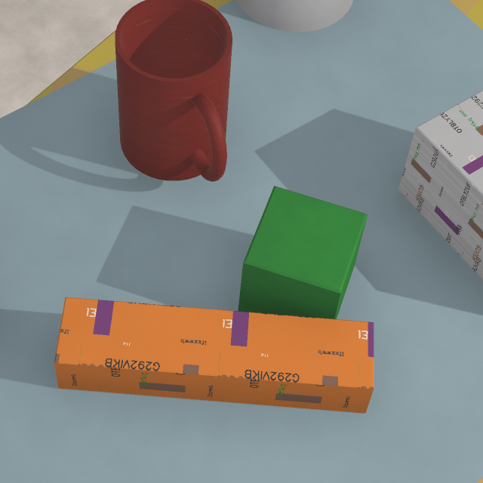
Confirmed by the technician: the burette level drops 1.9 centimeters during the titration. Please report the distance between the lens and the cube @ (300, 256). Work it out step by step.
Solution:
Physical span ≈ 6.5 cm
Edges: (250, 246), (350, 277)
Span in pixels = √((350 − 250)² + (277 − 246)²) = 105 px
Focal length ≈ 1160 px
Distance from the camera = focal length × physical span / span in pixels = 1160 × 6.5 / 105 = 71.8 cm
